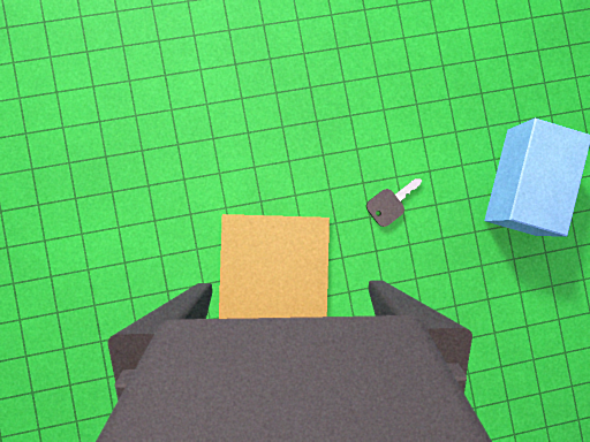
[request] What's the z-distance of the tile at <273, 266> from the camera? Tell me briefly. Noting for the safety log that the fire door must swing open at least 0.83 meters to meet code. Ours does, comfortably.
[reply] Relative to the camera, the tile at <273, 266> sits at a depth of 0.27 meters.
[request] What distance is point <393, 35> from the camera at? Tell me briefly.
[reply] Point <393, 35> is at a depth of 0.28 meters.
